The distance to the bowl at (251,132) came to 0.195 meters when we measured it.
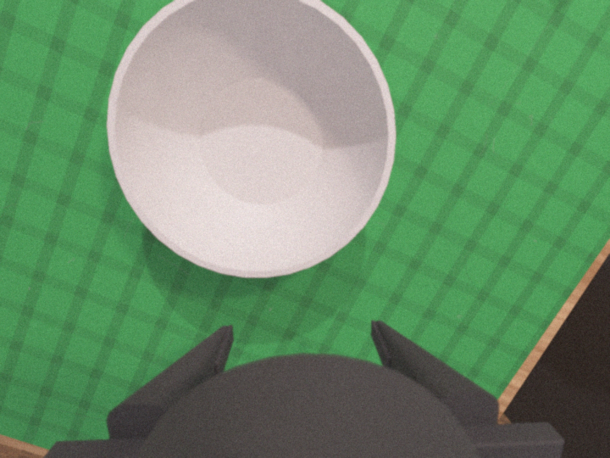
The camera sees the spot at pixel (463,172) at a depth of 0.21 meters.
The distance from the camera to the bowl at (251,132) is 0.195 meters.
